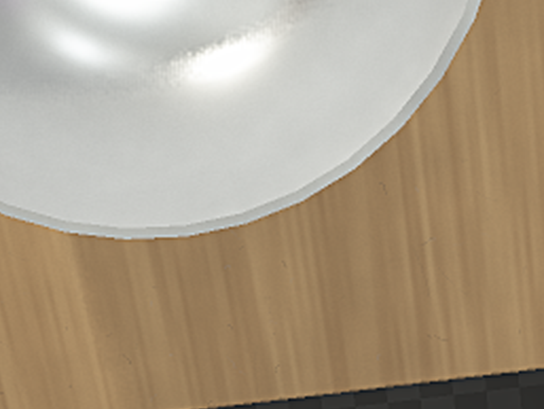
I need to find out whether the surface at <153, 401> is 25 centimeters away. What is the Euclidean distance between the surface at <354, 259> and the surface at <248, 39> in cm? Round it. ~9 centimeters
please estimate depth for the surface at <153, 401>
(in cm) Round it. It's about 34 centimeters away.
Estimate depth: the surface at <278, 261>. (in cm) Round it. Its depth is about 32 centimeters.
